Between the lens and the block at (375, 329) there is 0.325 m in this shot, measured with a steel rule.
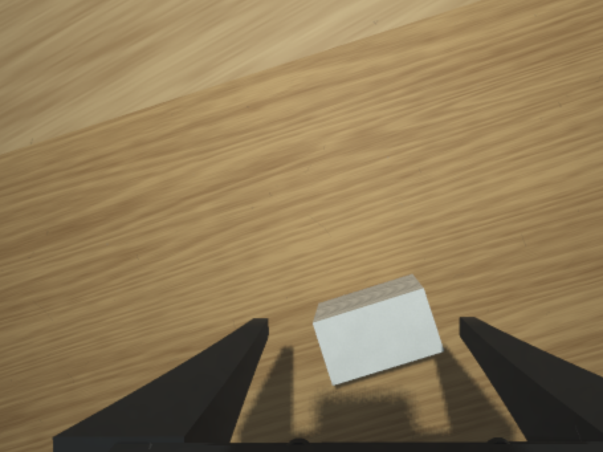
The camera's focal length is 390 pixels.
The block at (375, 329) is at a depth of 0.325 m.
